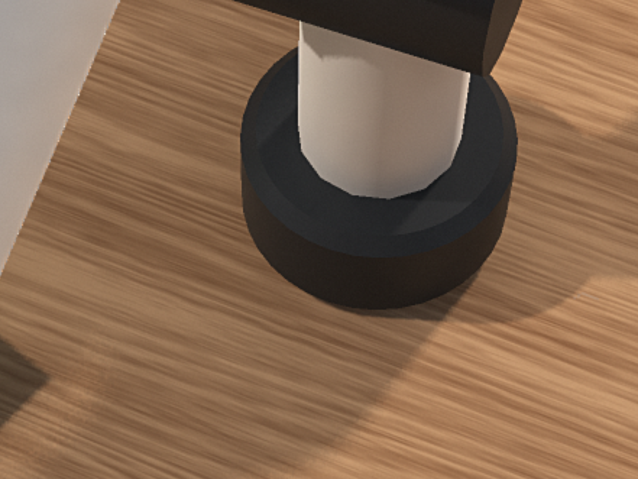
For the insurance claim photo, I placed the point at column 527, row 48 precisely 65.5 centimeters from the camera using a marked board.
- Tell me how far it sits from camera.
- 65.5 centimeters.
